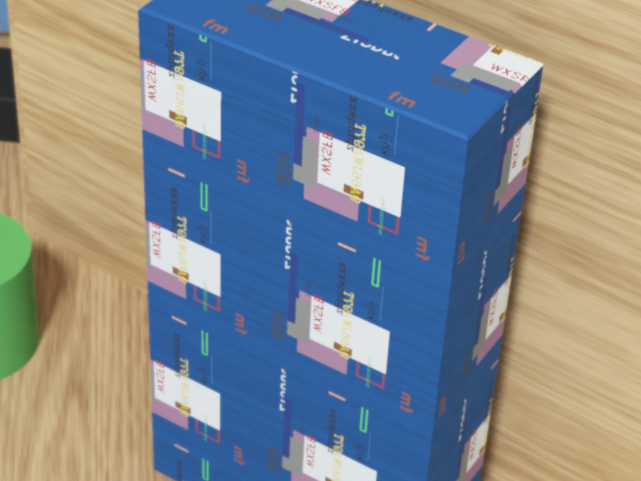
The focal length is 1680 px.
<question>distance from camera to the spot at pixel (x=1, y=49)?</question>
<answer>670 millimeters</answer>
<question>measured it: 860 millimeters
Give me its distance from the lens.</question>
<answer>860 millimeters</answer>
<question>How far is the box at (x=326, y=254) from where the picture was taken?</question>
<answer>552 millimeters</answer>
